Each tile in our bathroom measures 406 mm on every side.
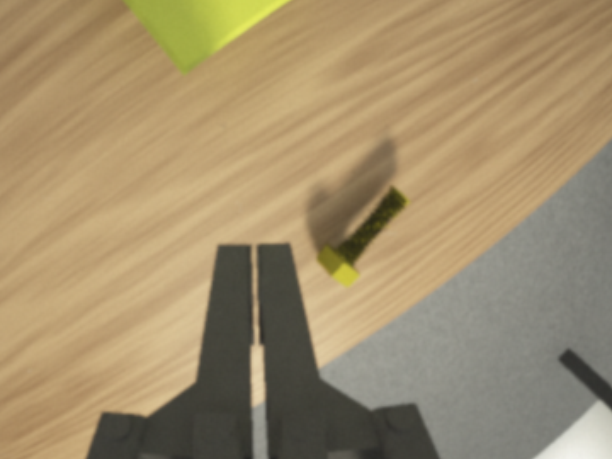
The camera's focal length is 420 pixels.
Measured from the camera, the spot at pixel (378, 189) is 178 mm away.
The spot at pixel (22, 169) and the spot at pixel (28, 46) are 44 mm apart.
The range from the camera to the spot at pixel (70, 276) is 148 mm.
